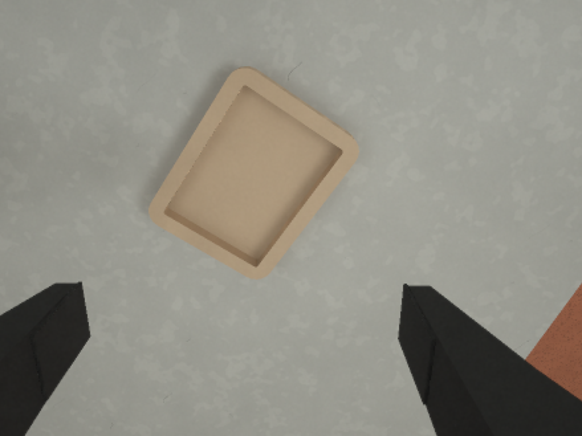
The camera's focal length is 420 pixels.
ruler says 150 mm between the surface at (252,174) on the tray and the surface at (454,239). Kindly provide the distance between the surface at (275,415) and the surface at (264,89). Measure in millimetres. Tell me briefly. Measured point to point, the surface at (275,415) and the surface at (264,89) are 275 mm apart.
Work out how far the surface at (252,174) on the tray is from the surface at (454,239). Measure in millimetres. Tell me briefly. From the surface at (252,174) on the tray to the surface at (454,239) it is 150 mm.
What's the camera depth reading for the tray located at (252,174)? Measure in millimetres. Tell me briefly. The tray located at (252,174) sits 275 mm from the camera.
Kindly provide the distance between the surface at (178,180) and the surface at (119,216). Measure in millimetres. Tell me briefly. Going straight from the surface at (178,180) to the surface at (119,216) covers 59 mm.
